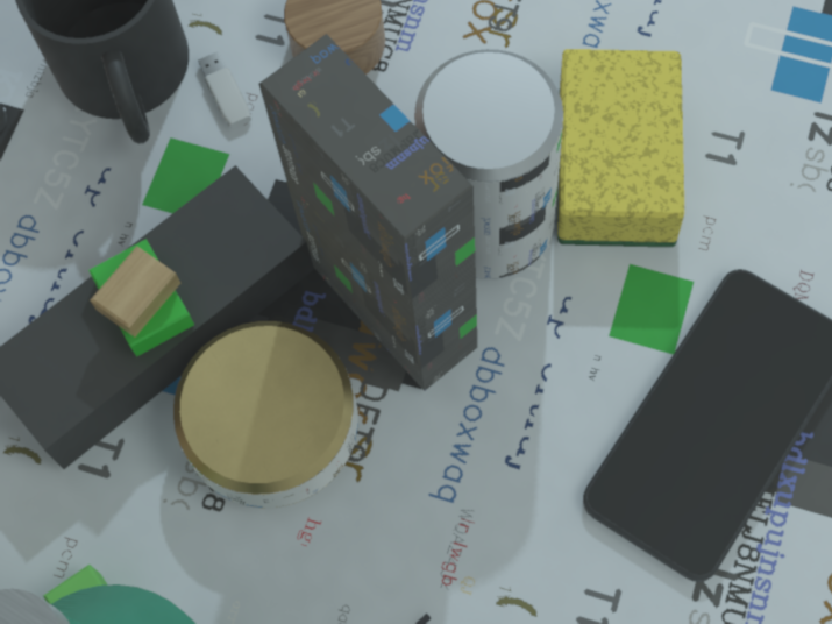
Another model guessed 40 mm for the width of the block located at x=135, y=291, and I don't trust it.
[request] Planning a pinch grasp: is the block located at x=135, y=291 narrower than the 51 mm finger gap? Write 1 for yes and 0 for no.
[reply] 1
